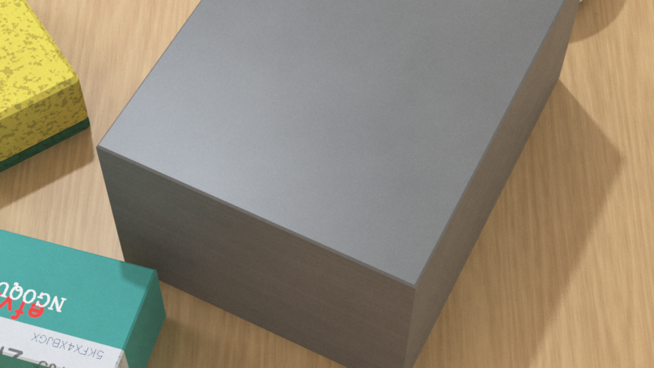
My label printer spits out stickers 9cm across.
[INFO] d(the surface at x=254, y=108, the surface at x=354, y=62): 4cm
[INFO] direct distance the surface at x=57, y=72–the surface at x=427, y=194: 18cm
